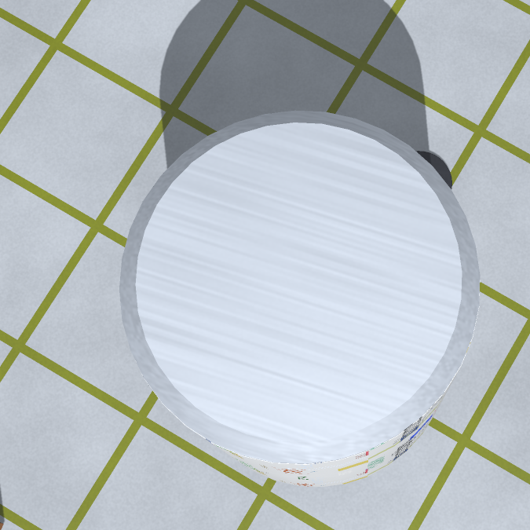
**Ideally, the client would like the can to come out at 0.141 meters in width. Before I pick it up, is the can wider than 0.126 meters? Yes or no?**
No

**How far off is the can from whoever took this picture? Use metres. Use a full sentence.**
The range from the camera to the can is 0.259 meters.

